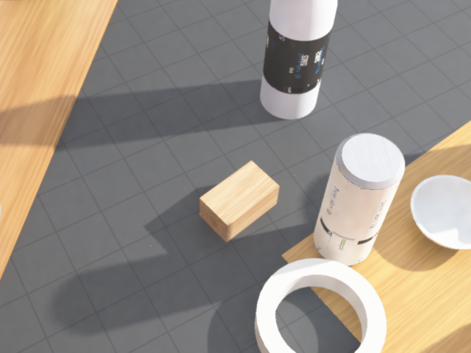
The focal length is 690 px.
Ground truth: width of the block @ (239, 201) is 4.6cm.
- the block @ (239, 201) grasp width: 4.6cm
